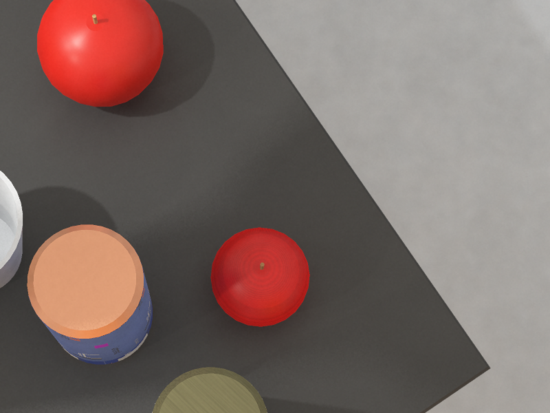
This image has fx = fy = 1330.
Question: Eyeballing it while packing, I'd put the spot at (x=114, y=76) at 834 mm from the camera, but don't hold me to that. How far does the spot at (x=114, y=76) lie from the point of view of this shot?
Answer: 848 mm.

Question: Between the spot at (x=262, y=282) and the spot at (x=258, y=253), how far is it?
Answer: 18 mm.

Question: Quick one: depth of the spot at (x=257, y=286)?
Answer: 825 mm.

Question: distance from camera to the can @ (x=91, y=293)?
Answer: 753 mm.

